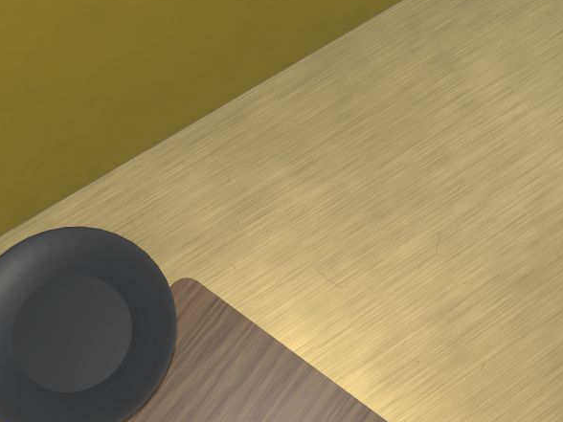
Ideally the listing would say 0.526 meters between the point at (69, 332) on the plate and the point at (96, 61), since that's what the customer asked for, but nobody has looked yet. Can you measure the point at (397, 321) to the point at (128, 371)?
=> About 0.205 meters.
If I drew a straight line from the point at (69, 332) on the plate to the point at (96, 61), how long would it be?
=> About 0.382 meters.
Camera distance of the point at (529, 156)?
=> About 0.679 meters.
